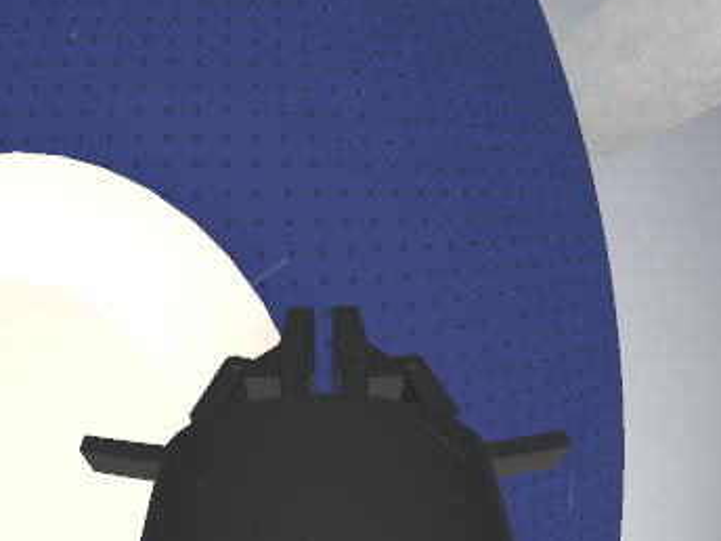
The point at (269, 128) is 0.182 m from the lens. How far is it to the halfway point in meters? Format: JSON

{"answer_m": 0.091}

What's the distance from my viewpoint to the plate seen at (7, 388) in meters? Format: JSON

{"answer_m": 0.129}

